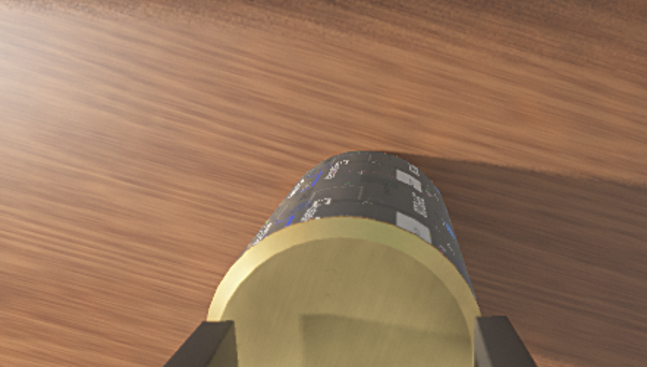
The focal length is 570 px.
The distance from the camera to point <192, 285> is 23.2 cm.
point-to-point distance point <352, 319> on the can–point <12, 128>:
16.6 cm
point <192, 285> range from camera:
23.2 cm
